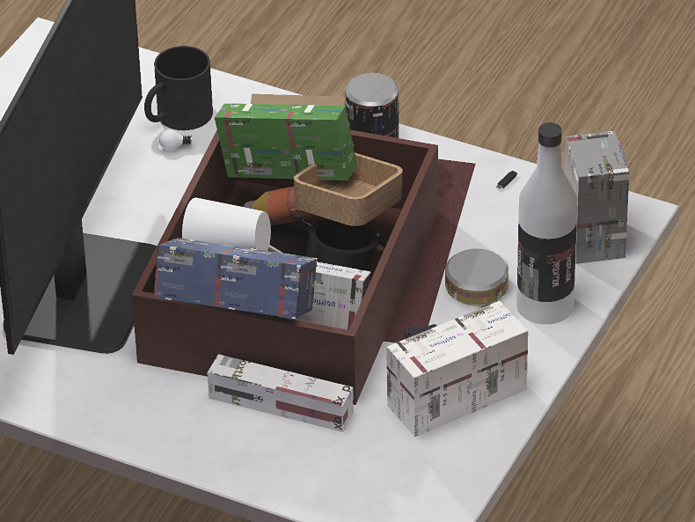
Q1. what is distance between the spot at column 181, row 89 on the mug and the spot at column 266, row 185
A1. 0.19 meters

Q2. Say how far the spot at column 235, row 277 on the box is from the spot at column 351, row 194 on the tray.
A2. 0.29 meters

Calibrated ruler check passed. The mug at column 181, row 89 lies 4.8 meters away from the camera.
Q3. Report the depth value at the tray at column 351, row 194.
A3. 4.58 meters

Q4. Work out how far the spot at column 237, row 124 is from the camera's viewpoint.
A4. 4.59 meters

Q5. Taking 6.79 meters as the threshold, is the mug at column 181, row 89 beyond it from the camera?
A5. No

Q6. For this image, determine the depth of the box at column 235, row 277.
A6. 4.36 meters

